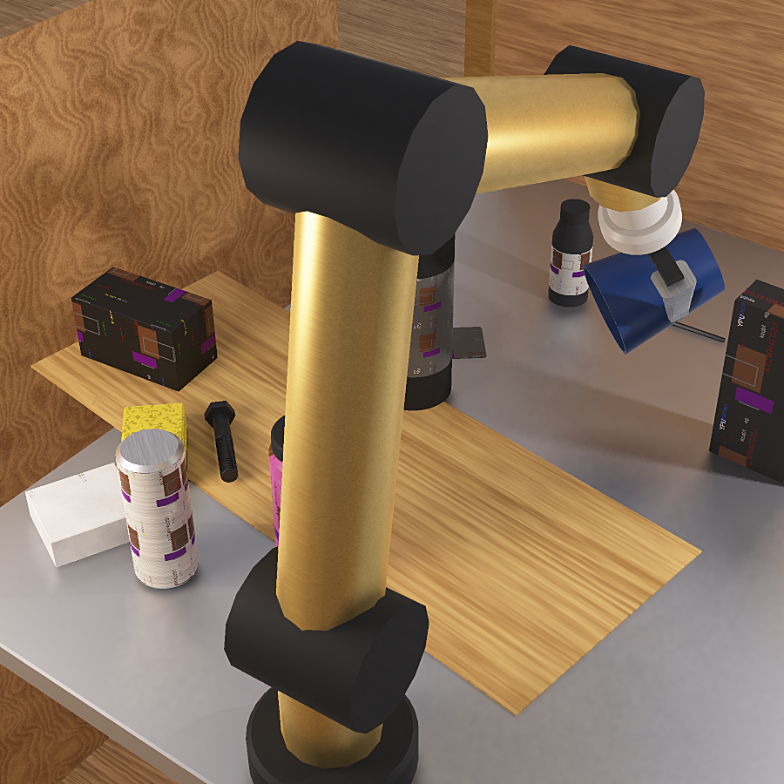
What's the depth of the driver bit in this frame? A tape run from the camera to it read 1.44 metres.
1.44 metres
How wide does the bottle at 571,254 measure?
0.04 metres
